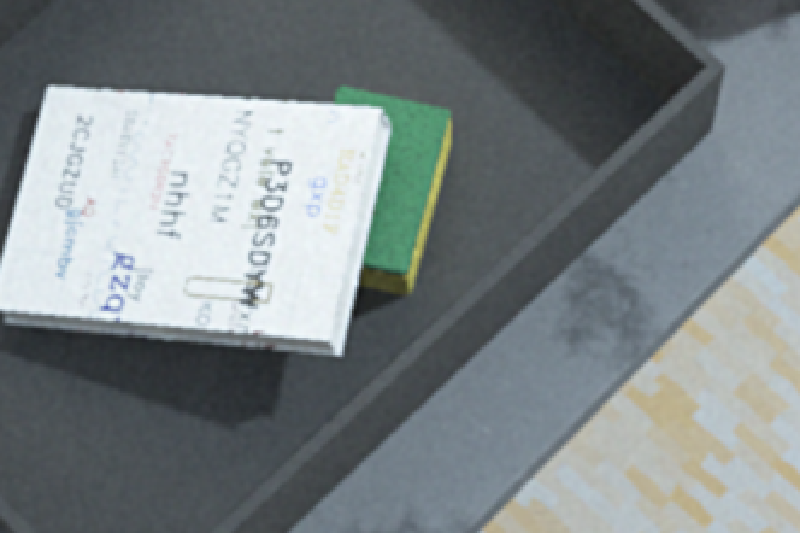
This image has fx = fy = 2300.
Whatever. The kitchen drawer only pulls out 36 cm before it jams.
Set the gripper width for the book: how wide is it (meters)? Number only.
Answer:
0.126
